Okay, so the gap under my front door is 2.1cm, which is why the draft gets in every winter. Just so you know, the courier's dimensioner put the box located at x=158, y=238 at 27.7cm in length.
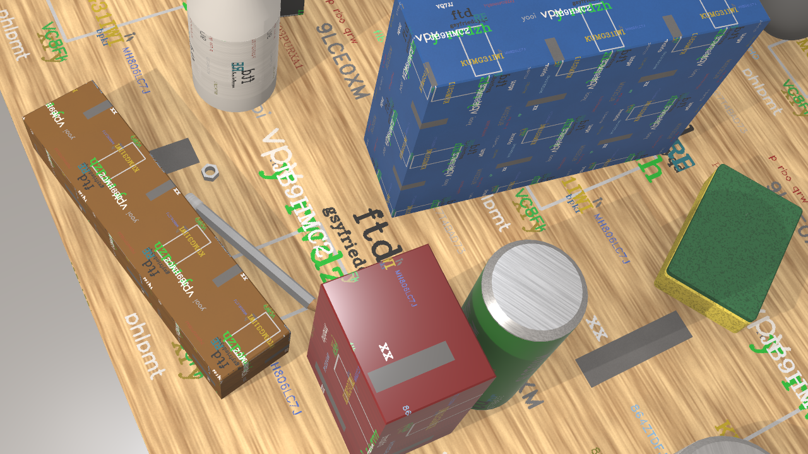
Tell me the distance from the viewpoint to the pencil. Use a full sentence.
The distance between the lens and the pencil is 79.6cm.

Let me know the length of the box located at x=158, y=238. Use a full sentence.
The overall length of the box located at x=158, y=238 works out to 27.7cm.

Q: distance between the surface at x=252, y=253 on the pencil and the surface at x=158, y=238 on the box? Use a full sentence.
Going straight from the surface at x=252, y=253 on the pencil to the surface at x=158, y=238 on the box covers 8.2cm.

